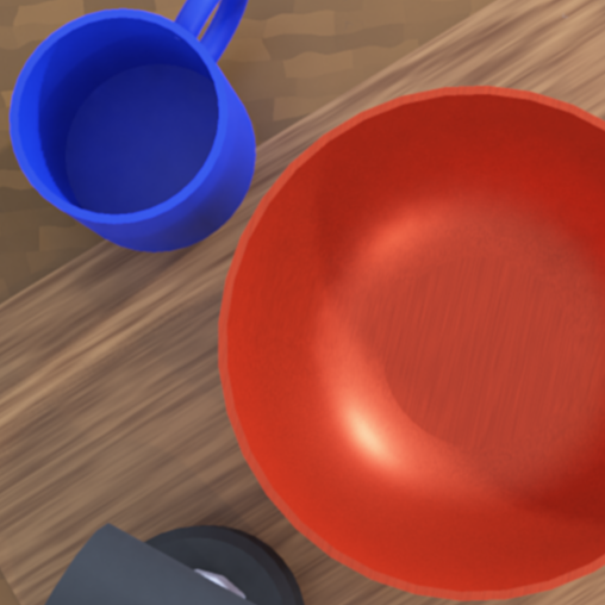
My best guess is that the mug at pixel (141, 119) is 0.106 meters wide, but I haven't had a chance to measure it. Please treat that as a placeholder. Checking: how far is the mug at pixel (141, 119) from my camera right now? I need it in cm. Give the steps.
True size ≈ 8.1 cm
Edge pixels: (10, 110), (241, 104)
Apparent size = √((241 - 10)² + (110 - 104)²) = 231 px
Focal length ≈ 1920 px
Distance from the camera = focal length × true size / apparent size = 1920 × 8.1 / 231 = 67.3 cm
